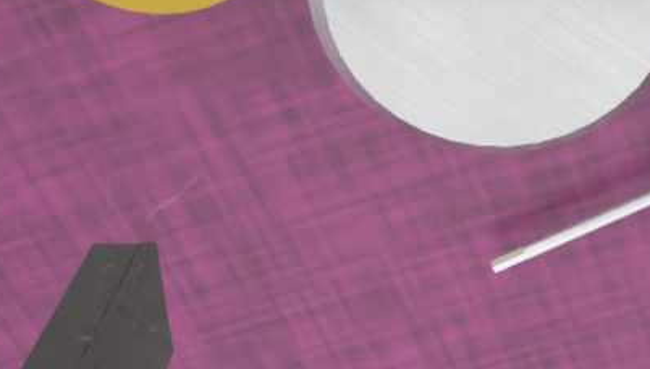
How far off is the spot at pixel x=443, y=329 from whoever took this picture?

around 33.6 cm

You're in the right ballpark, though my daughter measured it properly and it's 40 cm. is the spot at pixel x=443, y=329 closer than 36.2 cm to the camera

no

